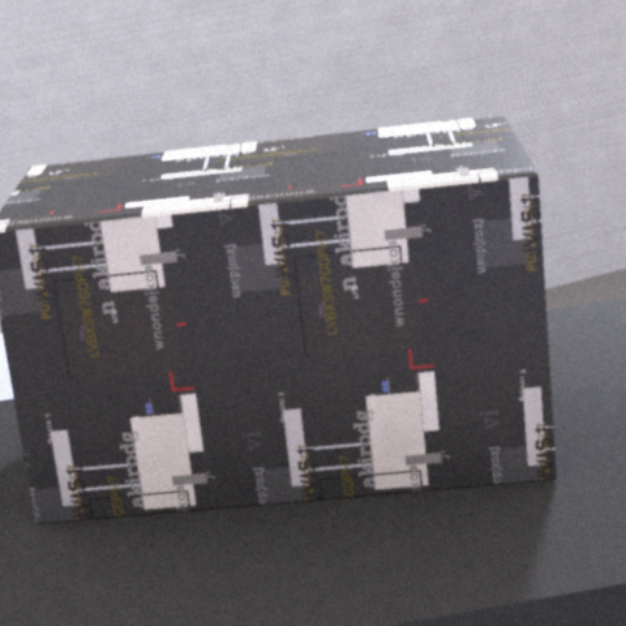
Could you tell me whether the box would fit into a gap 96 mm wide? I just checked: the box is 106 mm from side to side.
no
